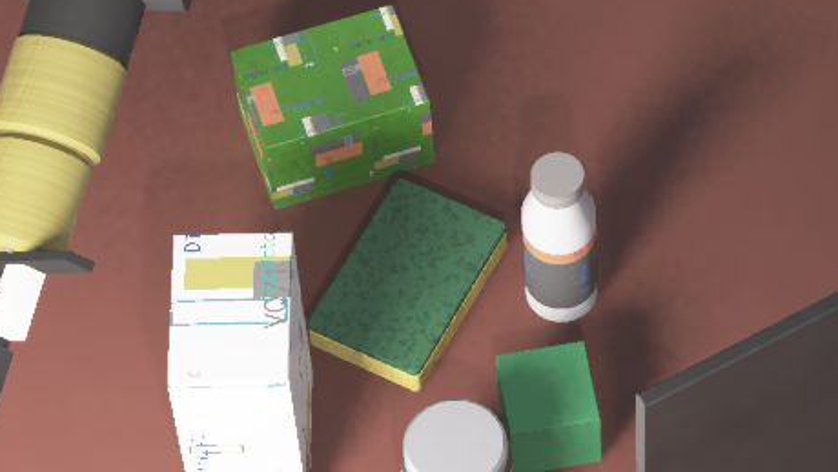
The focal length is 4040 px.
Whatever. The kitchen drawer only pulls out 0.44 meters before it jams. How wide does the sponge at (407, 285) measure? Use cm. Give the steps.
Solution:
Distance: about 237.1 cm
Endpoints: (353, 250), (463, 317)
Size in pixels = sqrt((463 - 353)^2 + (317 - 250)^2) = 129 px
Actual size = distance * size in pixels / focal length = 237.1 * 129 / 4040 = 7.6 cm
